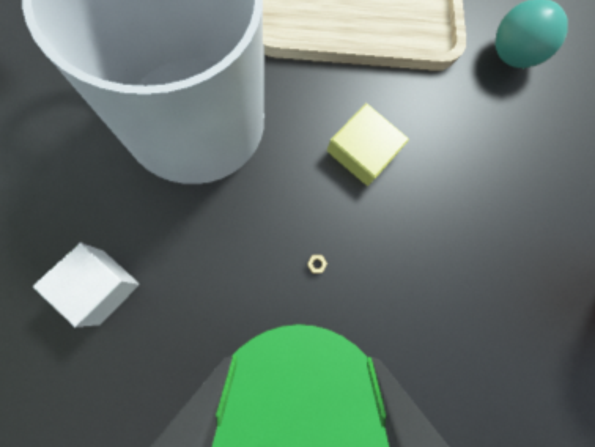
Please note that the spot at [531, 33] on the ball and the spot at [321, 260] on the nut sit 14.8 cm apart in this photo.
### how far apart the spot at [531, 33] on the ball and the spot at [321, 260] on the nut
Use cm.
14.8 cm.

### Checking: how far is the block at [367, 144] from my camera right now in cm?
17 cm.

